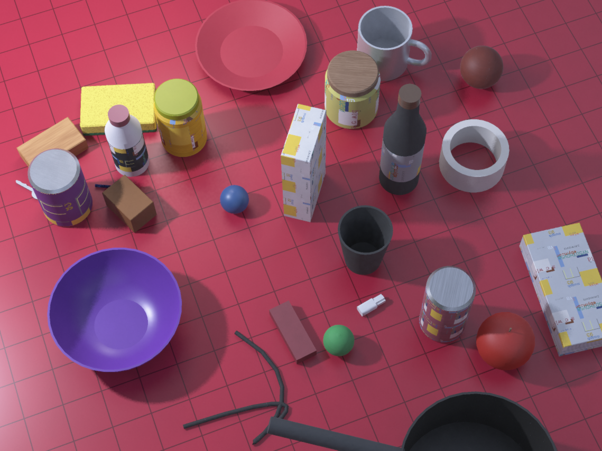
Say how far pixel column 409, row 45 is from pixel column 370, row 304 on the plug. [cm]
Straight line: 42 cm.

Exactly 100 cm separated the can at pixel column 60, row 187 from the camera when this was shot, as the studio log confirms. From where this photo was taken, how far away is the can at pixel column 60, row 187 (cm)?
Using the given value, 100 cm.

